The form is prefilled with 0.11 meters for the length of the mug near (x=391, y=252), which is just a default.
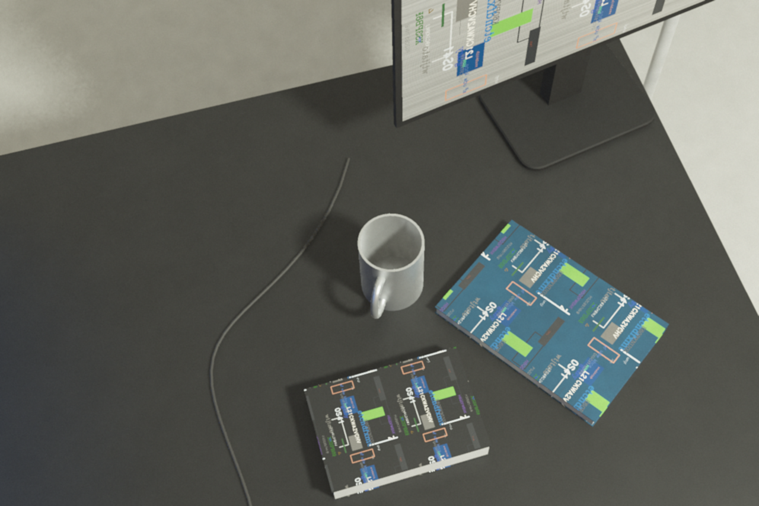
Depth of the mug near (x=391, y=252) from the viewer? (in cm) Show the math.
True span ≈ 13.1 cm
Edges: (388, 213), (397, 310)
Span in the image = √((397 - 388)² + (310 - 213)²) = 97 px
Focal length ≈ 1020 px
Distance from the camera = focal length × true span / span in the image = 1020 × 13.1 / 97 = 137.8 cm
